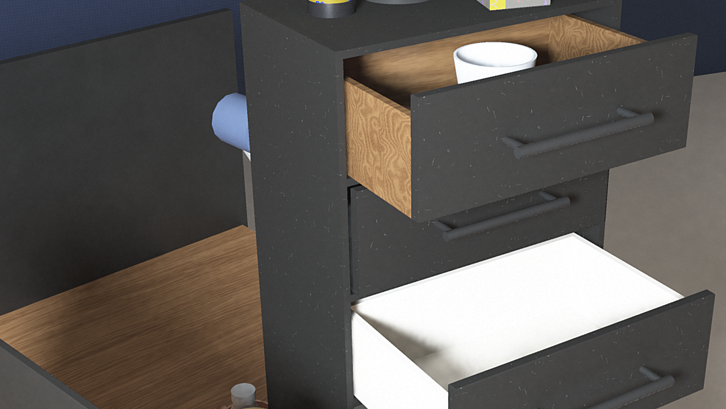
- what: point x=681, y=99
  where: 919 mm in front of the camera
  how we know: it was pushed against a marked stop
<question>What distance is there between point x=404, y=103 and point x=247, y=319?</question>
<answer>634 mm</answer>
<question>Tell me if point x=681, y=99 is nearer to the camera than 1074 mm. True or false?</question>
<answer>true</answer>
